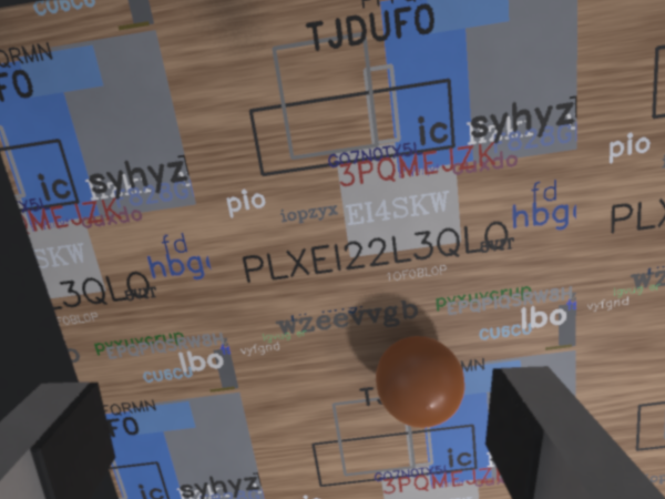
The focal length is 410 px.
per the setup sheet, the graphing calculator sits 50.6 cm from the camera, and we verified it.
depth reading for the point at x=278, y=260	27.9 cm
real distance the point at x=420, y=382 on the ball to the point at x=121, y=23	27.3 cm
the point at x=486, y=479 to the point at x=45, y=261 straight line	36 cm
